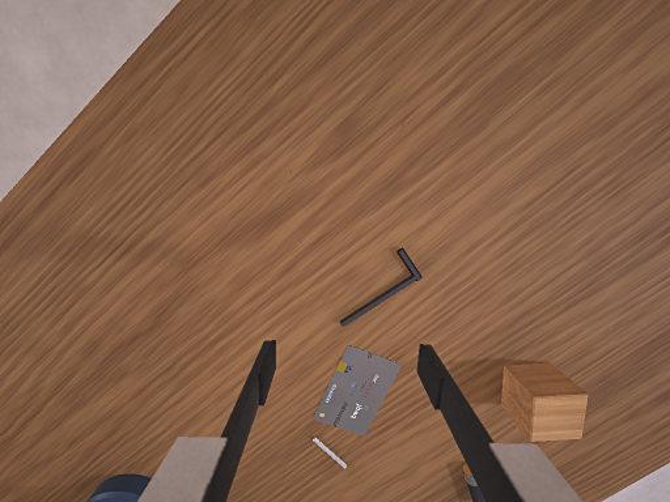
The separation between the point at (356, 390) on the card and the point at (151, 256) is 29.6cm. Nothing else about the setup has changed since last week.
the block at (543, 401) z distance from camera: 30.2cm.
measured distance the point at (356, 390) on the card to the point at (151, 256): 29.6cm.
